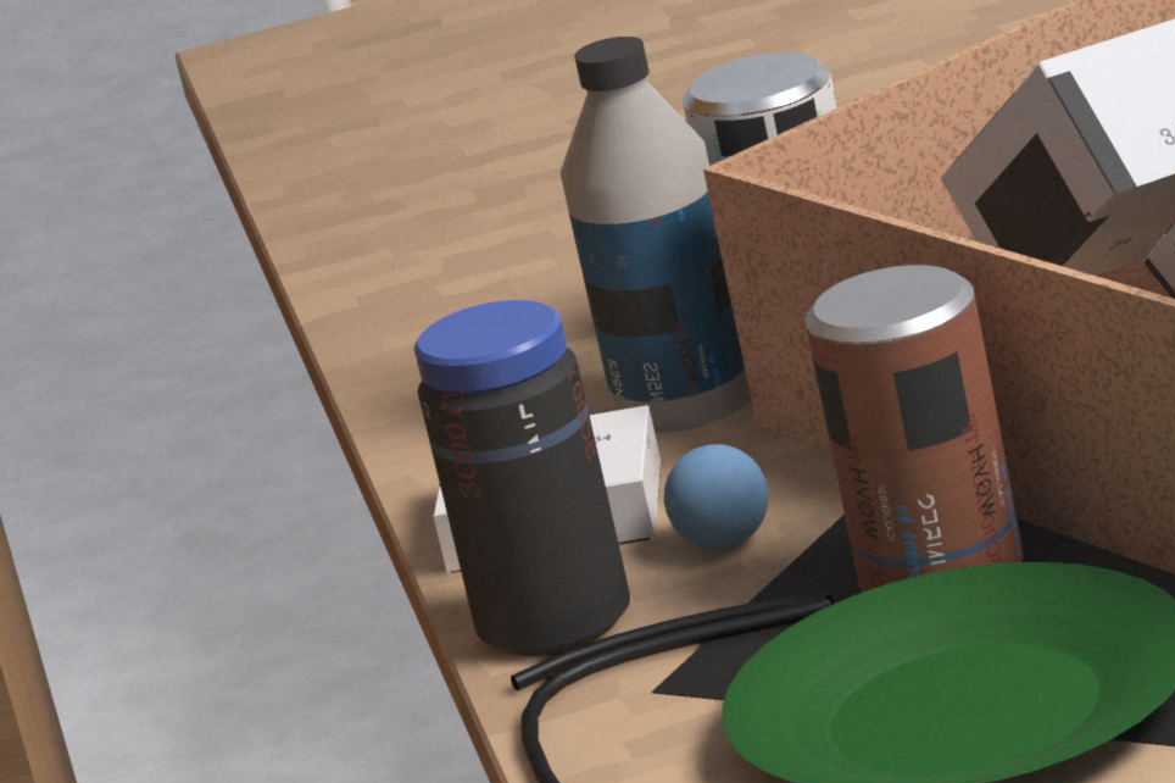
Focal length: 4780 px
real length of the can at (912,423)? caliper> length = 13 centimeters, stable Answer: 13 centimeters
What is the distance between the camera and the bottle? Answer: 221 centimeters
